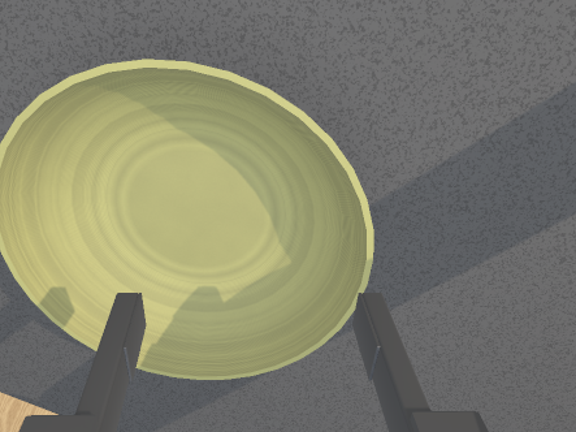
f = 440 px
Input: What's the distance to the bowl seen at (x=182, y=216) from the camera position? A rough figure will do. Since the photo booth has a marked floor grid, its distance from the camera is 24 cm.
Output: 24 cm
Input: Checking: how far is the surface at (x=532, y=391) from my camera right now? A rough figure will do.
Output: 31 cm
